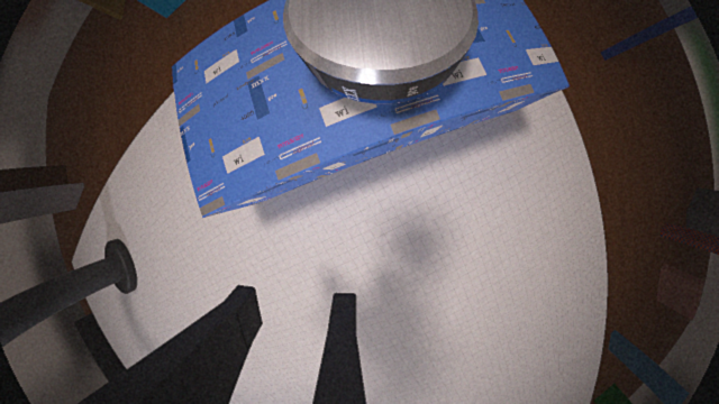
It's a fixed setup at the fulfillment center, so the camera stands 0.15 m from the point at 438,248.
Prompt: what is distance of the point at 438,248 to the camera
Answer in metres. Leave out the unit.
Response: 0.15

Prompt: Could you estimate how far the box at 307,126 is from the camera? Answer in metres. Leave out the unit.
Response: 0.088

